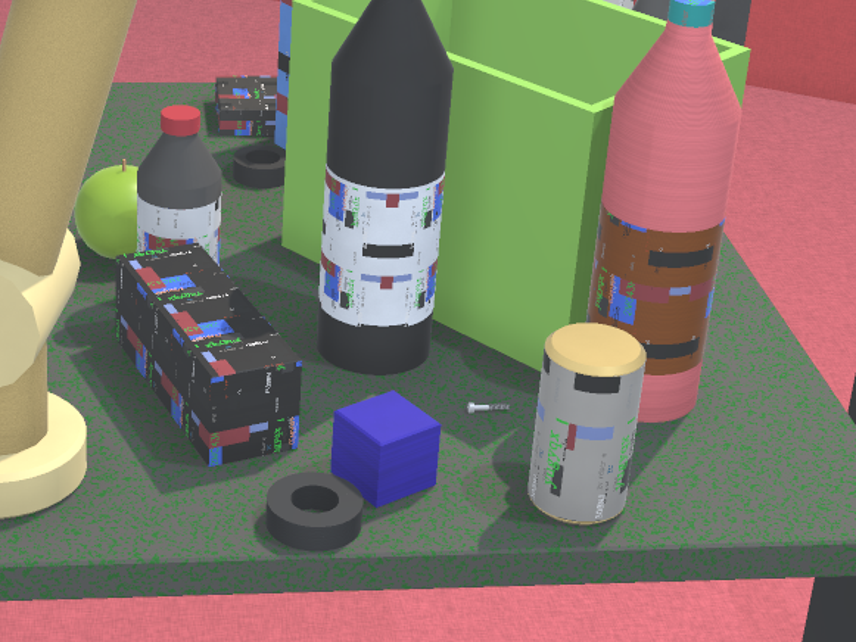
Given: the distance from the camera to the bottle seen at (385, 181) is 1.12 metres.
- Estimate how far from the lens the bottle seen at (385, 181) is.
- 1.12 metres
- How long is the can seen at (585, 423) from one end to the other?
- 0.11 metres
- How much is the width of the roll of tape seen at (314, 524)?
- 0.05 metres
